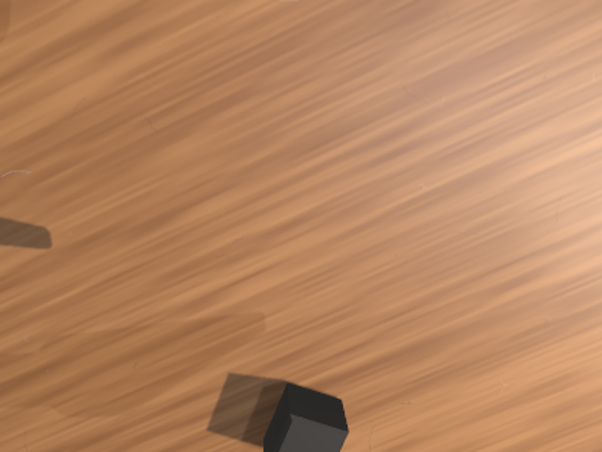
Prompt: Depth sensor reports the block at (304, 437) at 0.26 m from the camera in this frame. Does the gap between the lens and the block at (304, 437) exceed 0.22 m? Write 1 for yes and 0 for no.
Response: 1

